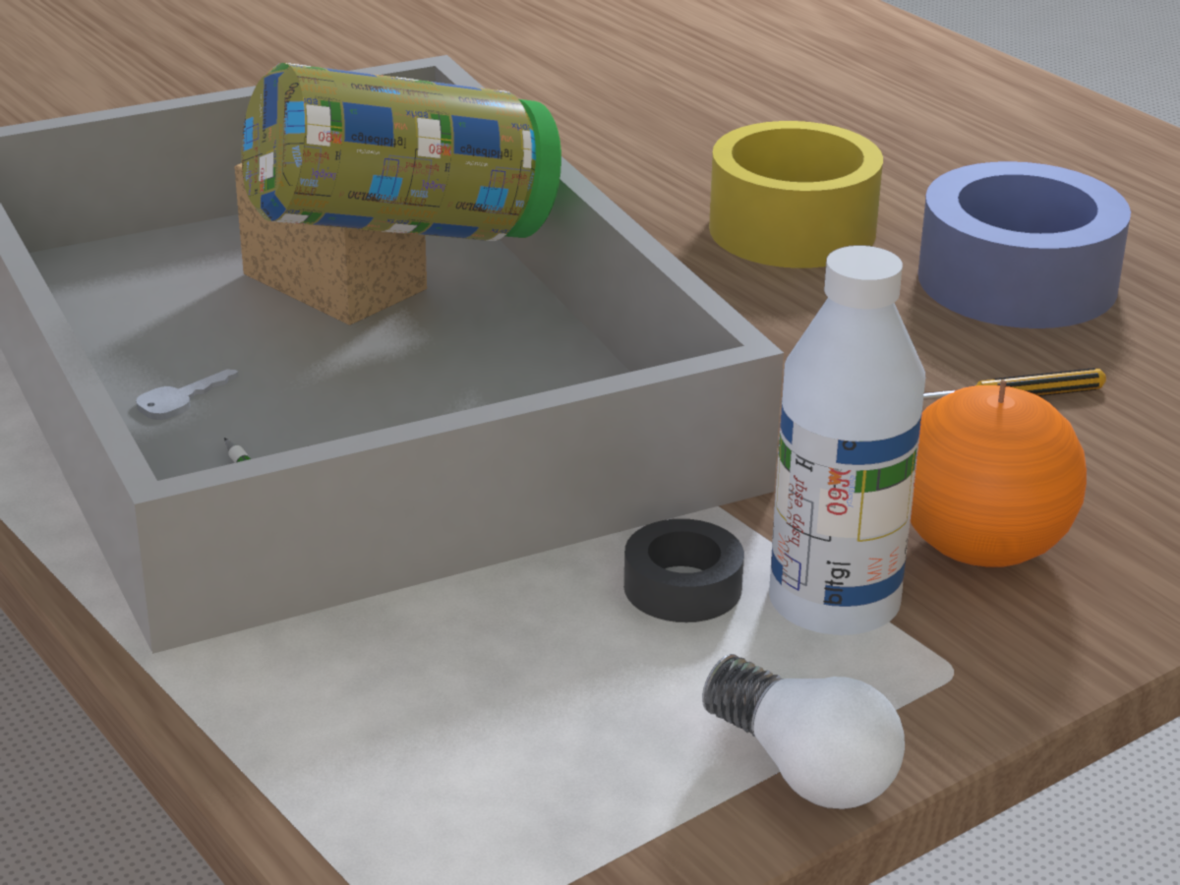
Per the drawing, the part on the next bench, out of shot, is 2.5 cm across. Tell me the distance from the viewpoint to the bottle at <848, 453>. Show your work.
Physical size ≈ 5.7 cm
Edge pixels: (780, 433), (918, 447)
Size in the image = √((918 − 780)² + (447 − 433)²) = 139 px
Focal length ≈ 2120 px
Depth = focal length × physical size ÷ size in the image = 2120 × 5.7 ÷ 139 = 86.9 cm
